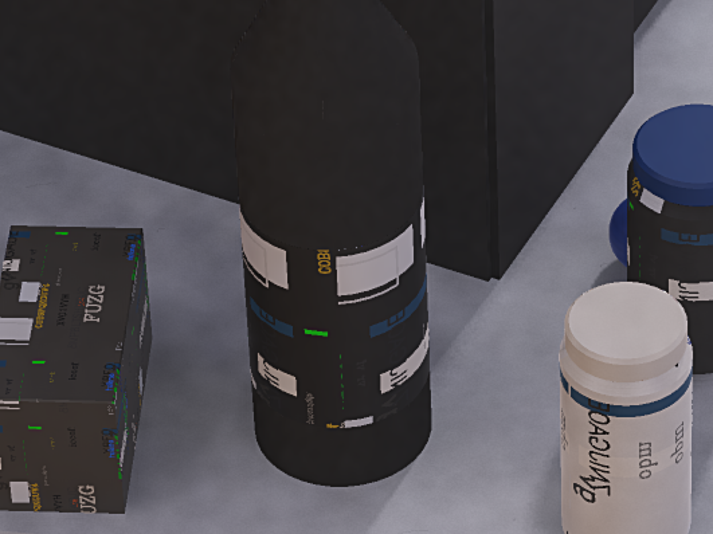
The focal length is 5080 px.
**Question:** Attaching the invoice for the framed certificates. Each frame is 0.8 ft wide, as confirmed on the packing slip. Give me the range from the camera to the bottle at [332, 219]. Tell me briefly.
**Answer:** In camera coordinates, the bottle at [332, 219] has a depth of 7.8 ft.

